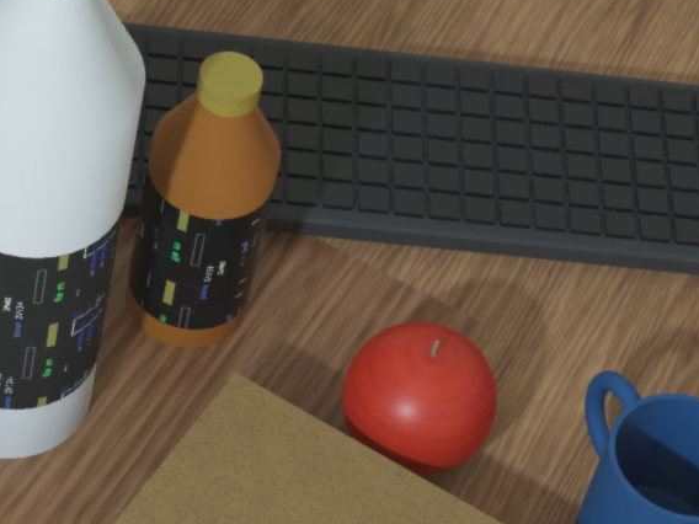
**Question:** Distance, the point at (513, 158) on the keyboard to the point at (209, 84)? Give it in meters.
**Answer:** About 0.26 m.

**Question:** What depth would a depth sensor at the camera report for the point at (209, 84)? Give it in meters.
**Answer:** About 1.46 m.

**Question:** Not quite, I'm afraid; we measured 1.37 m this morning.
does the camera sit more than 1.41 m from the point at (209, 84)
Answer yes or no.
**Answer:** No.

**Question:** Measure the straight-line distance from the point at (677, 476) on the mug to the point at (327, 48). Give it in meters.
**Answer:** About 0.3 m.

